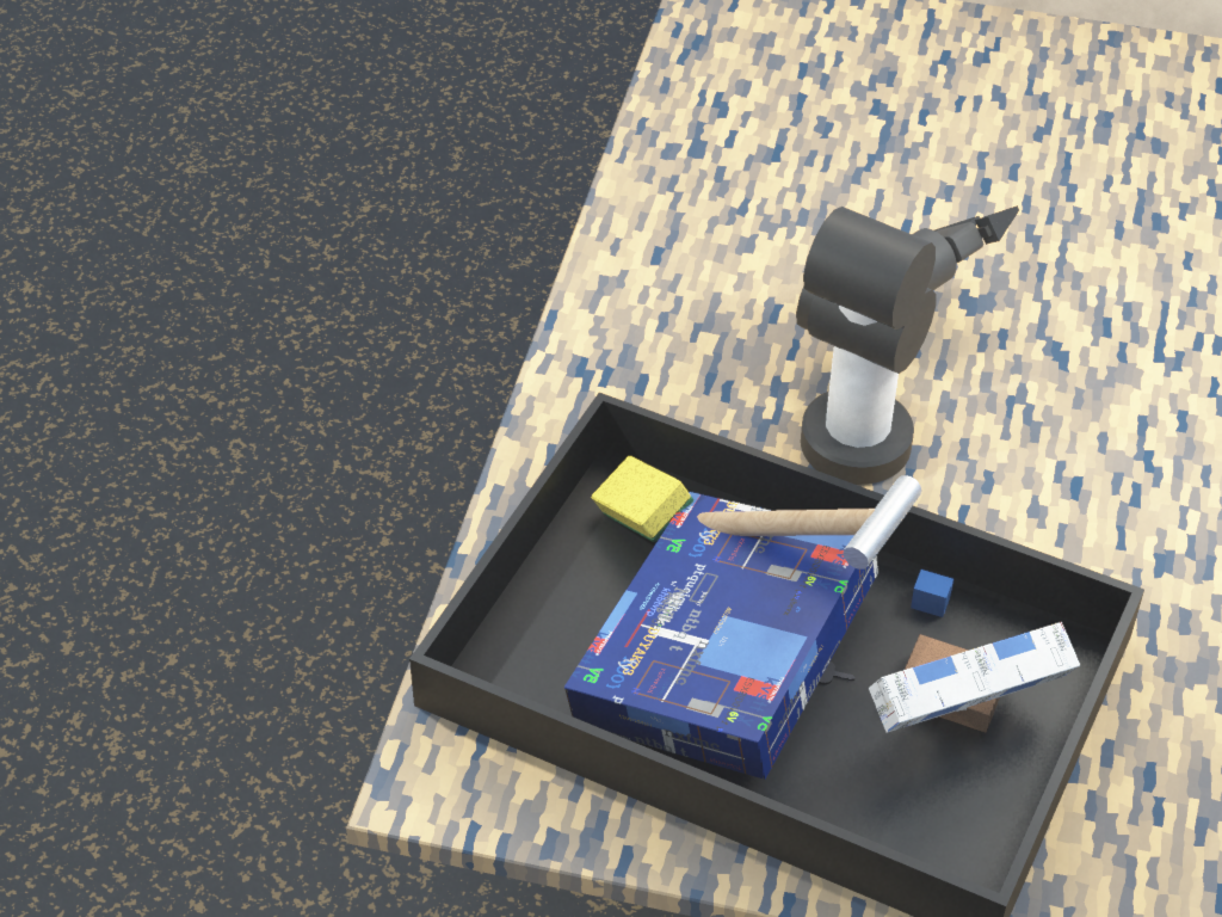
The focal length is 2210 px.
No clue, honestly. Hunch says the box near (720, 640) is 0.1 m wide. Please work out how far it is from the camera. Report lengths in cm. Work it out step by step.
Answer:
True span ≈ 21.3 cm
Endpoints: (632, 582), (817, 682)
Span in the image = √((817 - 632)² + (682 - 582)²) = 210 px
Depth = focal length · true span / span in the image = 2210 · 21.3 / 210 = 224.2 cm
